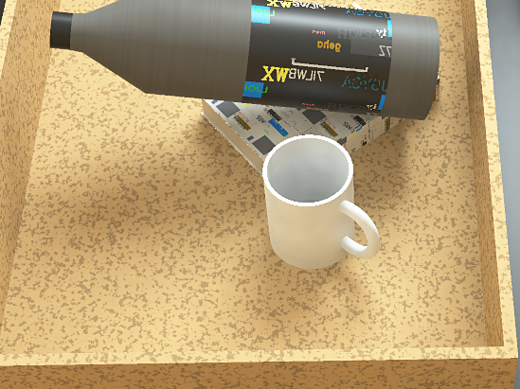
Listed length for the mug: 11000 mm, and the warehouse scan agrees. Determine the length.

It looks closer to 108 mm, so I'd double-check that 11000 mm.

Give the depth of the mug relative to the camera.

1048 mm

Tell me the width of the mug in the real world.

69 mm

